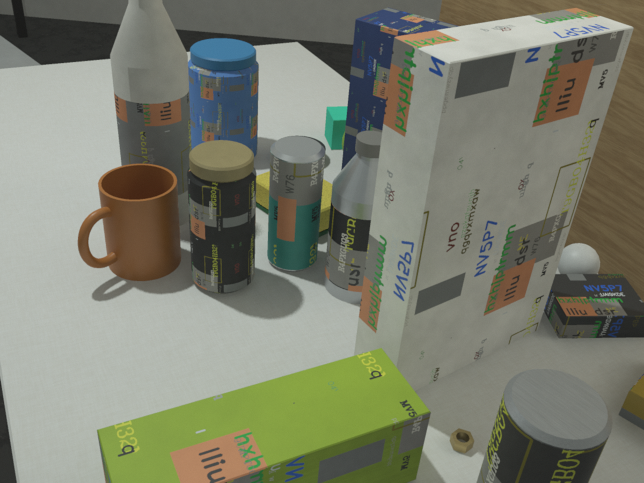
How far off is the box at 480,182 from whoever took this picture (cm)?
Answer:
Estimated at 49.9cm.
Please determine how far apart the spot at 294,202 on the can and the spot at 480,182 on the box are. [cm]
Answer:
About 22.6cm, straight-line.
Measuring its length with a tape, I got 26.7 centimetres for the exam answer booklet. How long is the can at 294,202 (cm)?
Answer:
That's around 13.9cm.
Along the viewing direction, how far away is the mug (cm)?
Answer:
65.9cm.
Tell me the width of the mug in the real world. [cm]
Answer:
roughly 9.4cm
